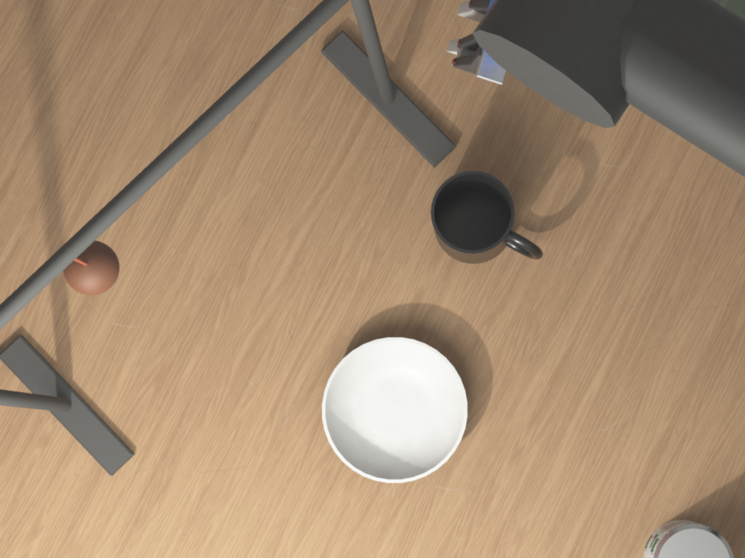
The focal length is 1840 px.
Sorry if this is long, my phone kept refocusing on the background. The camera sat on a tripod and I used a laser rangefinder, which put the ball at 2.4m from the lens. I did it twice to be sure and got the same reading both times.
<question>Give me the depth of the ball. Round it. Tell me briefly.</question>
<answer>That's 2.4m.</answer>
